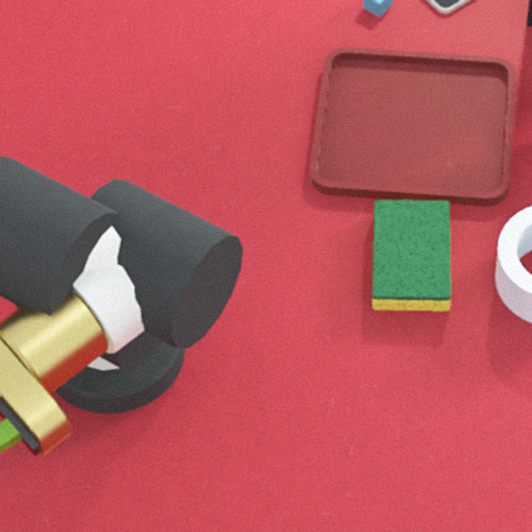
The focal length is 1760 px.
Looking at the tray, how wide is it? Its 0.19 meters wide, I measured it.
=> Based on your figure, 0.19 meters.
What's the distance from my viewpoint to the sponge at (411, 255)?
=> It's 1.61 meters away.
